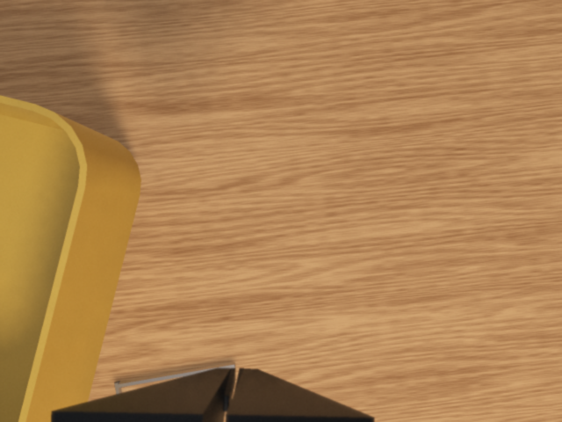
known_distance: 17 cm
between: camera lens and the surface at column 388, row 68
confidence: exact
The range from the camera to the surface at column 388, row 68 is 17 cm.
